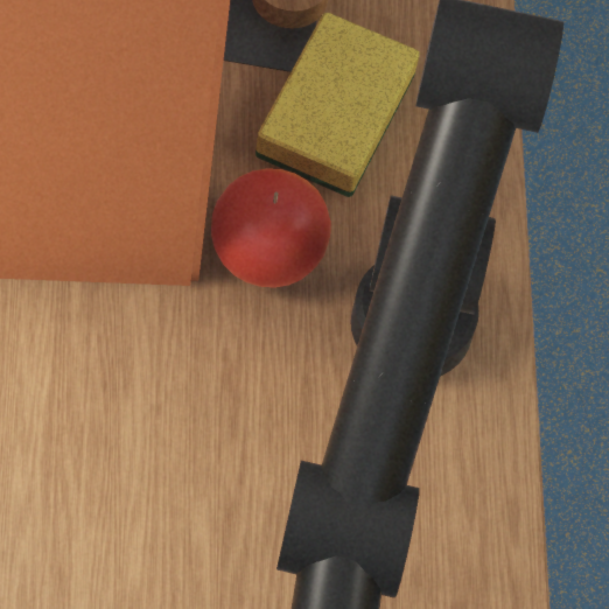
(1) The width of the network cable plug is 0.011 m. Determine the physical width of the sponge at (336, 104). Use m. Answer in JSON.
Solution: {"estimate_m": 0.07}
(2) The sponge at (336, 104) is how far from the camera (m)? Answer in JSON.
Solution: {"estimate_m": 1.62}
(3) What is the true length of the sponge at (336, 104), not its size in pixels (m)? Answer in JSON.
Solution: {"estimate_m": 0.11}
